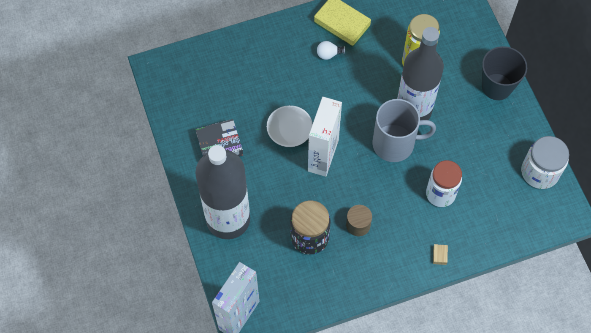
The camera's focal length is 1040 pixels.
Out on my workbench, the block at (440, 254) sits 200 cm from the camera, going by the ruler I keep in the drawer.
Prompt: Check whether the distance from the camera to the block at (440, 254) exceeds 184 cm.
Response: yes

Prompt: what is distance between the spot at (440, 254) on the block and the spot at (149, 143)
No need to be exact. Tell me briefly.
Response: It comes to 112 cm.

